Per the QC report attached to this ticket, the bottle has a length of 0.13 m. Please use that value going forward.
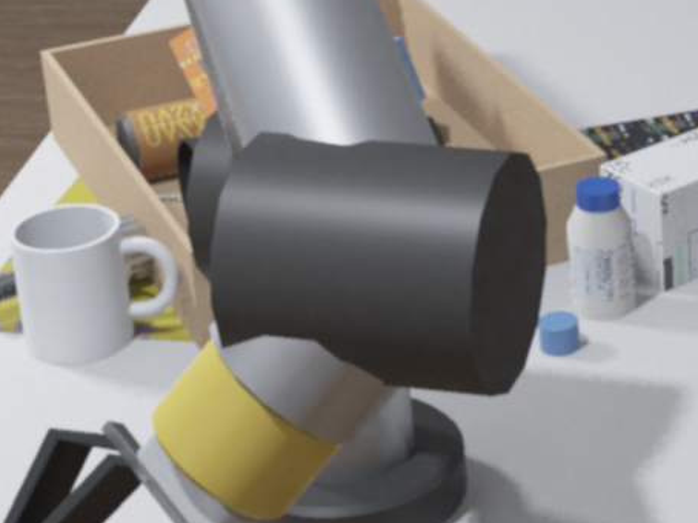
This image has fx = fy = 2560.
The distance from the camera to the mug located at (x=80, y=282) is 2.23 m.
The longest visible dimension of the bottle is 0.13 m.
